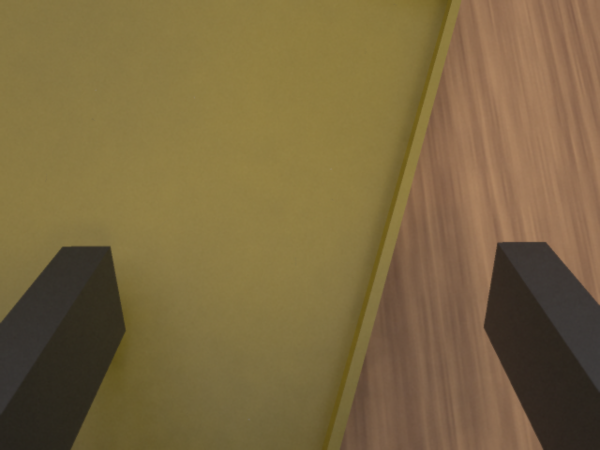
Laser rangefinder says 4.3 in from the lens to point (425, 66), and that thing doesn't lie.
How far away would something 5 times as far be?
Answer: 21.5 in.
